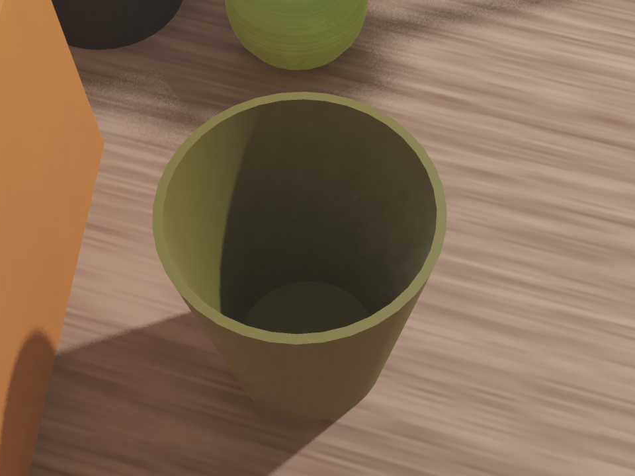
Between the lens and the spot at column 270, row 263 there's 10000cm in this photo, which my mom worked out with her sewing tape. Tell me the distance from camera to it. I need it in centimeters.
Roughly 35.5cm. The 10000cm figure must have the wrong number or unit.
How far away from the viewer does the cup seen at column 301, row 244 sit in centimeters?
35.1cm
